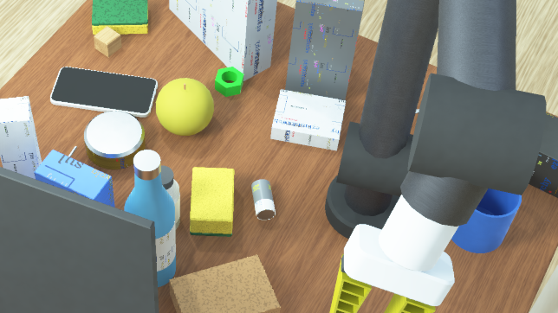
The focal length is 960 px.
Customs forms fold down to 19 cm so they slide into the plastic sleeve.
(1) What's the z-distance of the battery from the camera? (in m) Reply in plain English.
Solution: The range from the camera to the battery is 1.28m.
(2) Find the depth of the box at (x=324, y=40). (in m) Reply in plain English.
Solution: The range from the camera to the box at (x=324, y=40) is 1.33m.
